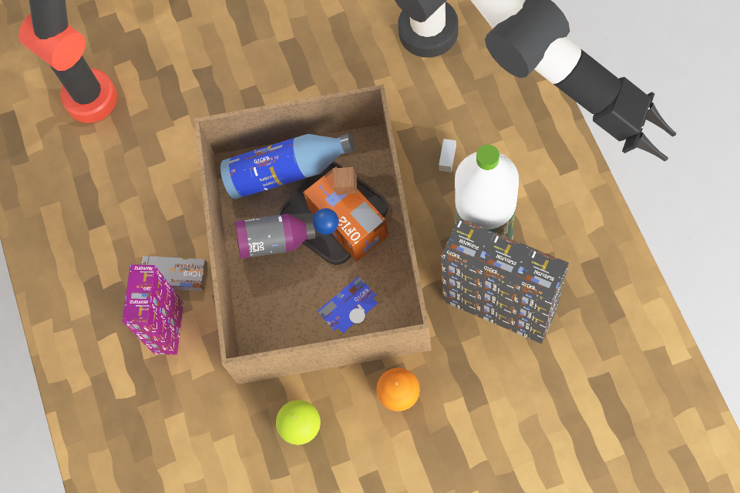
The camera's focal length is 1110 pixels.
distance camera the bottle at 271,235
171 cm
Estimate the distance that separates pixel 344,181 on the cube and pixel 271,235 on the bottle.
14 cm
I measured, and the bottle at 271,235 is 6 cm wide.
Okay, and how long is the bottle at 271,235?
12 cm
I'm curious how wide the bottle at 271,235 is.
6 cm
